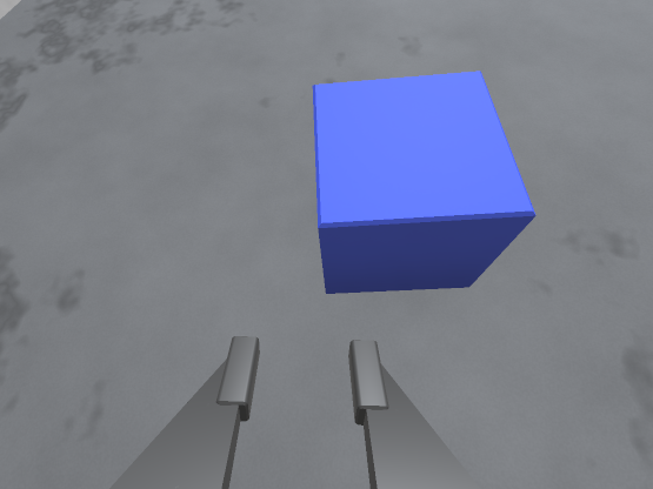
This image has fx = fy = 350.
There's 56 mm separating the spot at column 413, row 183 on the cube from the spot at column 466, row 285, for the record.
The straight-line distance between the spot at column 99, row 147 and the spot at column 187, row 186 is 57 mm.
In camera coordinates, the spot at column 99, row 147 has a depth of 172 mm.
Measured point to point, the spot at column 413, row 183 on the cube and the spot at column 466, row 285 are 56 mm apart.
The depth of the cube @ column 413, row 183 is 92 mm.
